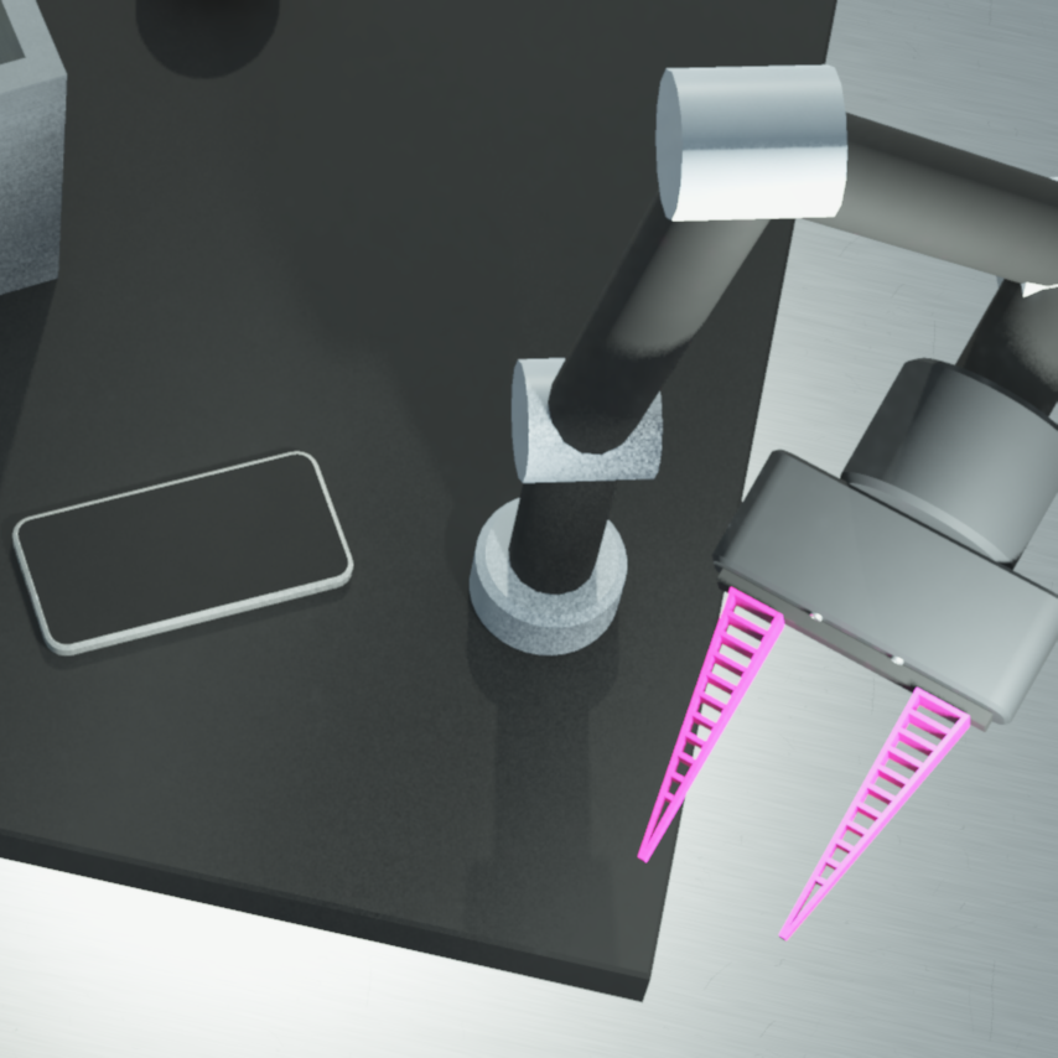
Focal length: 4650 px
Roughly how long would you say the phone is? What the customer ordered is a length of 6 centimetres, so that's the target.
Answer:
14 centimetres end to end.
